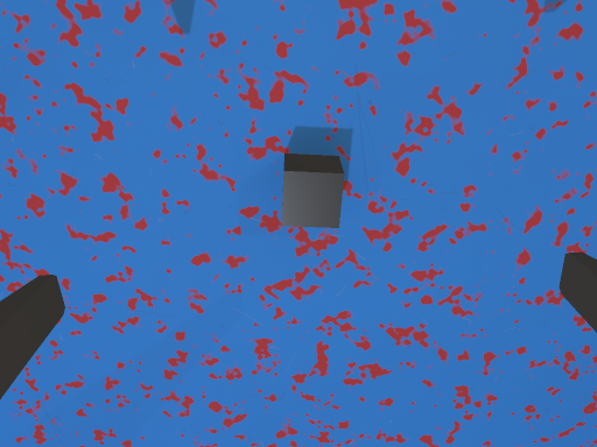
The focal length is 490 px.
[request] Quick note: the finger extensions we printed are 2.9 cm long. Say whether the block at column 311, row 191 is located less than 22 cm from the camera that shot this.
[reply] yep
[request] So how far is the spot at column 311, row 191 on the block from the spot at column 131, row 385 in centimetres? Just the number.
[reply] 13.4
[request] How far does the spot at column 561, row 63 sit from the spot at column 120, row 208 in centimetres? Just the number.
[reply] 16.9
